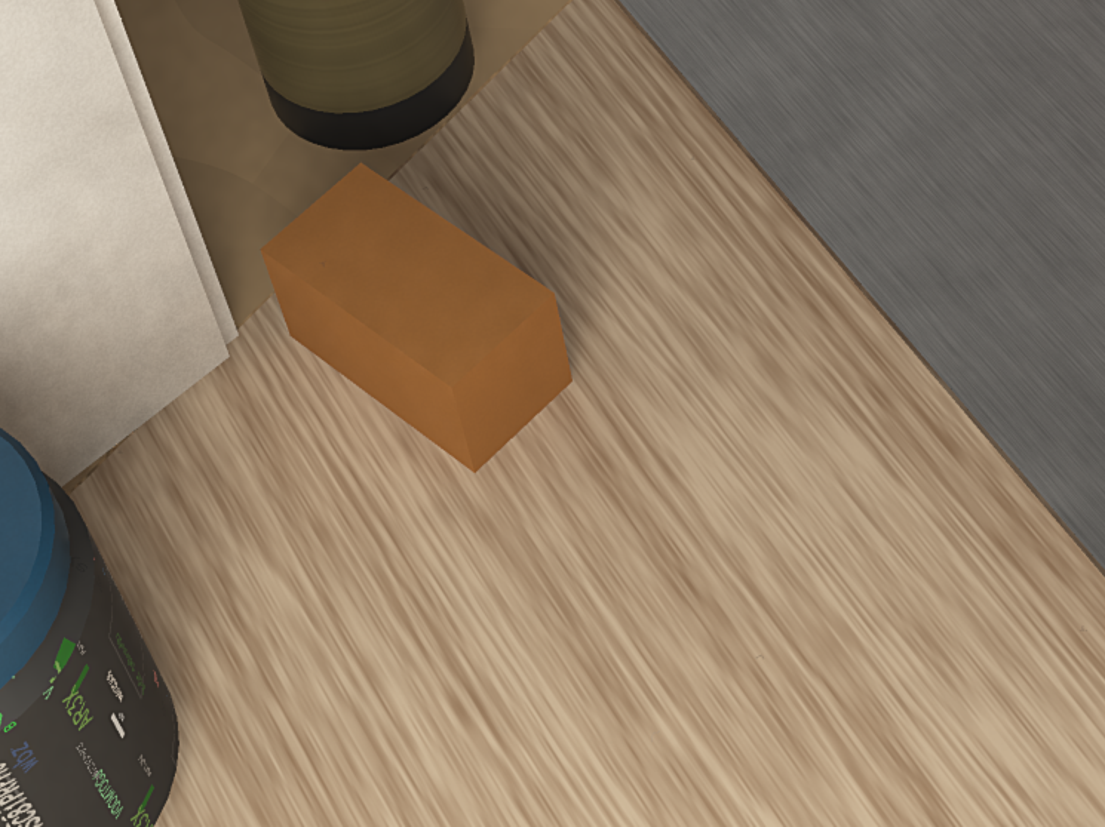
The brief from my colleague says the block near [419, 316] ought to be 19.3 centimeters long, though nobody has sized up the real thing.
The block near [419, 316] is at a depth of 57.8 centimeters.
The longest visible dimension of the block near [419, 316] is 7.5 centimeters.
